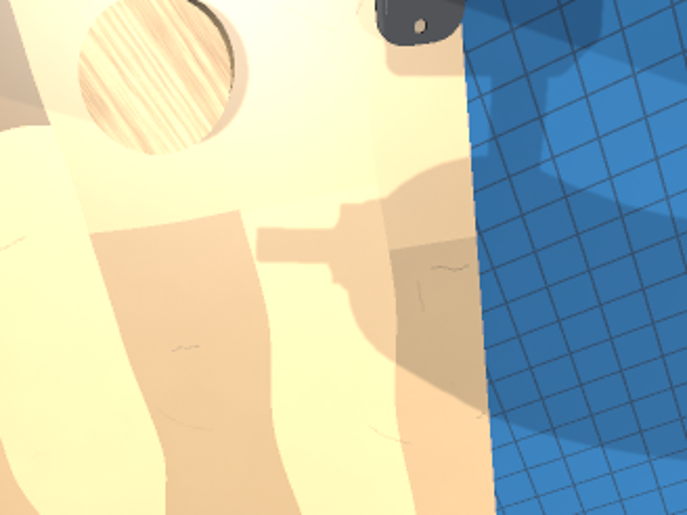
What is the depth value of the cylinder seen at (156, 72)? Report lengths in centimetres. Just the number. 23.4
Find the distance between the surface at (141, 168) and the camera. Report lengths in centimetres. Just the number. 26.7
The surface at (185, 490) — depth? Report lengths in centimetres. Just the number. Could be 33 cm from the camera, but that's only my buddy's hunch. 31.4
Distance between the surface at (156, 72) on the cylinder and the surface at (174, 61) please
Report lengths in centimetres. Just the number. 0.7
